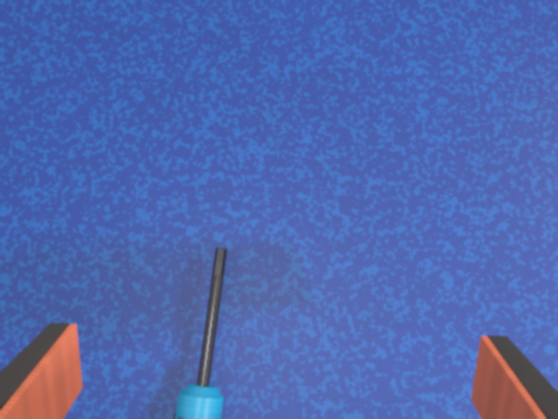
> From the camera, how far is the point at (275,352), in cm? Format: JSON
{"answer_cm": 18.6}
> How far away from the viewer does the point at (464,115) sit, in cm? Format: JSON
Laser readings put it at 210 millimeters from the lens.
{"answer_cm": 21}
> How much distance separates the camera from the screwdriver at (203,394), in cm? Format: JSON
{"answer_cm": 16.9}
